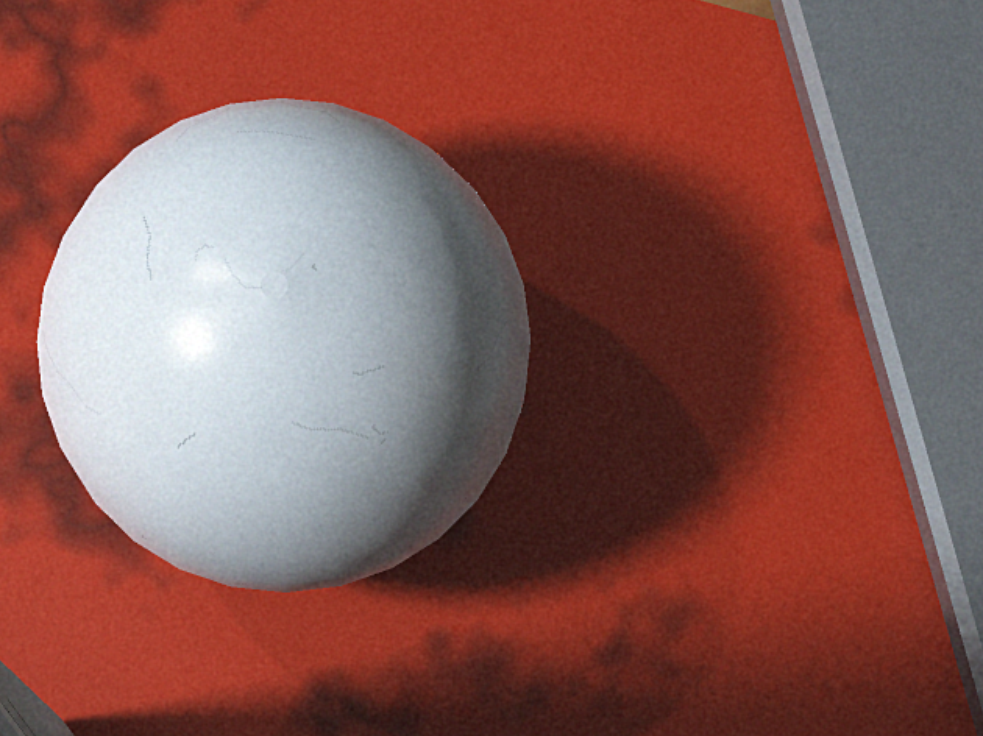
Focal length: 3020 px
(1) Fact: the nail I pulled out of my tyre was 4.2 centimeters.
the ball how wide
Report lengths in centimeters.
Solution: 6.5 cm.
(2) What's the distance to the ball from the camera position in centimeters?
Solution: 37.8 cm.
